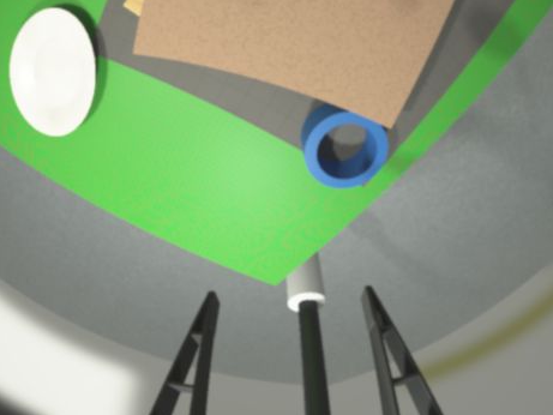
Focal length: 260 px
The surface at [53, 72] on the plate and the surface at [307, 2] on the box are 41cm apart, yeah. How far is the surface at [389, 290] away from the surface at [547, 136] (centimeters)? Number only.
215.5
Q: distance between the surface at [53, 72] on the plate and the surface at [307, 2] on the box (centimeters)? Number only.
41
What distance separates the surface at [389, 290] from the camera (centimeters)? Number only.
235.9
